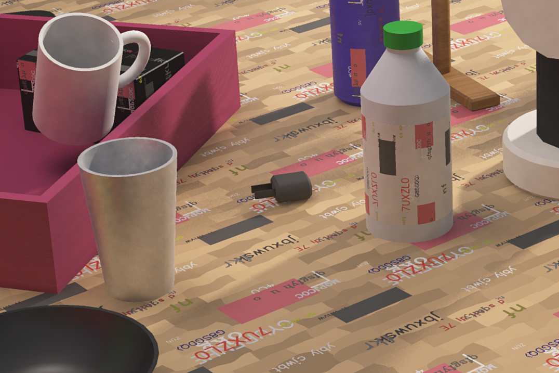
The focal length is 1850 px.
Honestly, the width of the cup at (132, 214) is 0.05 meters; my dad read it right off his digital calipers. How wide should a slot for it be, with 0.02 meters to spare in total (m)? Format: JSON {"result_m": 0.07}
